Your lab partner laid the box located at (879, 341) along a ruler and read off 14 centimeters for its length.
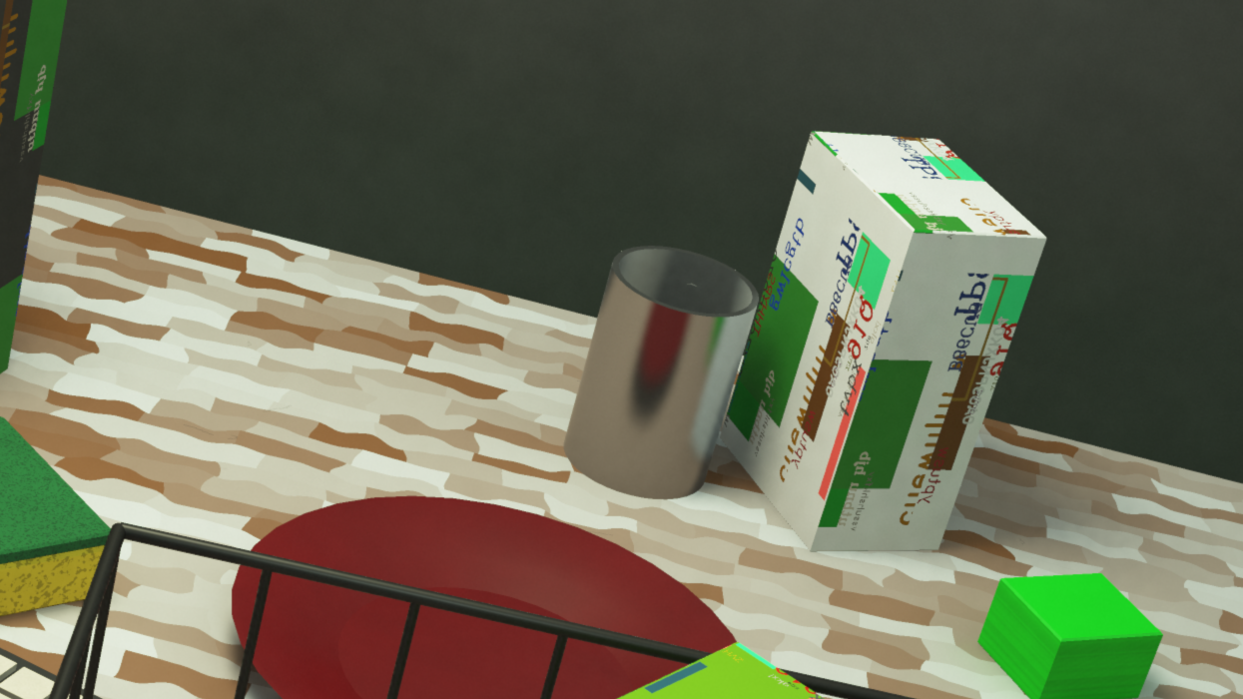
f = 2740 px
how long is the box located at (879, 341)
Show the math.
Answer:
True span = 14.0 cm (your figure)
No estimate is needed, so the answer is 14.0 cm.
